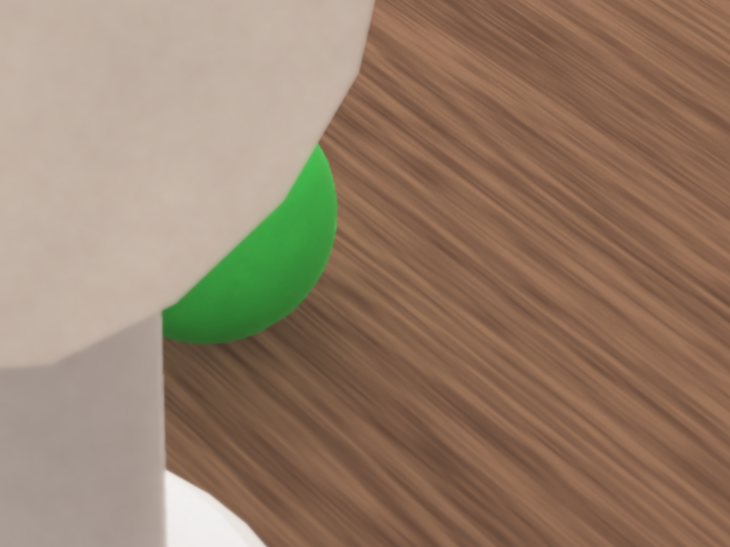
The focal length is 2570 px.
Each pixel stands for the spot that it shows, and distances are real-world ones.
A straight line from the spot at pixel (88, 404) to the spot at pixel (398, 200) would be 18.6cm long.
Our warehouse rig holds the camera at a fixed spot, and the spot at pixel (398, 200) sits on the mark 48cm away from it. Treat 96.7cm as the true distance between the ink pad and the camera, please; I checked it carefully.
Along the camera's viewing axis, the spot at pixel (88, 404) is 28.9cm out.
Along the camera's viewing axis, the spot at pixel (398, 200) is 48cm out.
